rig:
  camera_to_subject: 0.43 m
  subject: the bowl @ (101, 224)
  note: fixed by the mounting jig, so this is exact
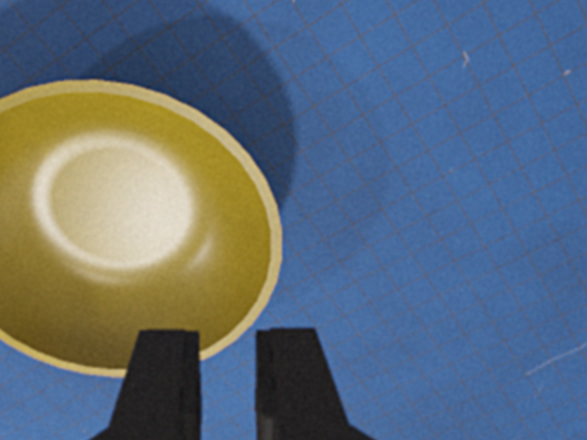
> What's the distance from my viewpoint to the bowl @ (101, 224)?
0.43 m.
